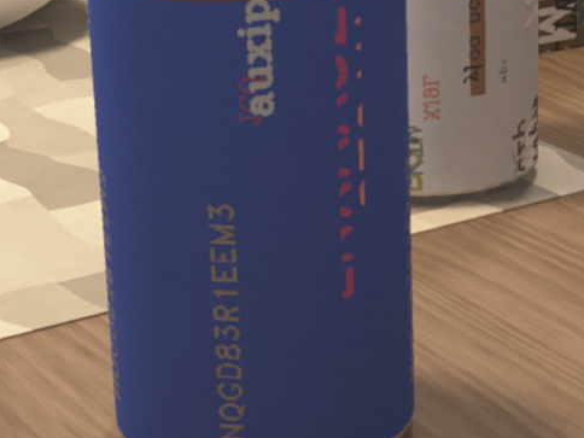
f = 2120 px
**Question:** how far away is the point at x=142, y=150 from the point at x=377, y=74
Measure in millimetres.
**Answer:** roughly 49 millimeters

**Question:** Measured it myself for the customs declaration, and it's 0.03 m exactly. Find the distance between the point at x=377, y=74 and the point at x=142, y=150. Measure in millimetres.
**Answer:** I get 30 millimeters.

